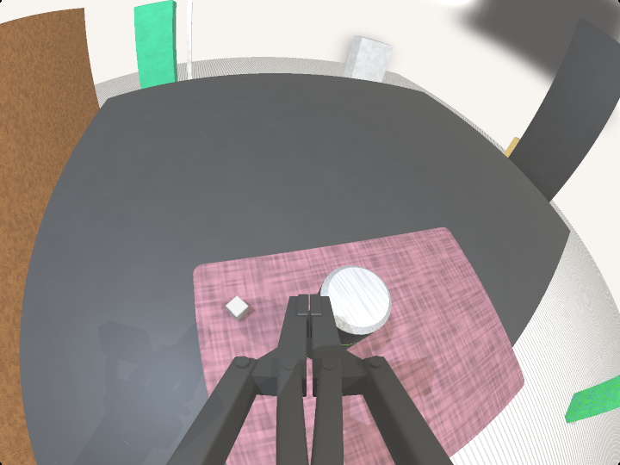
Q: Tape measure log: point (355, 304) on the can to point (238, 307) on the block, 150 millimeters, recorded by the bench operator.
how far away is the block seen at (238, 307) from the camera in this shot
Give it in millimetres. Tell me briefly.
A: 249 millimeters.
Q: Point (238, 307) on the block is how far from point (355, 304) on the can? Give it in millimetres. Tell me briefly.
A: It's 150 millimeters.
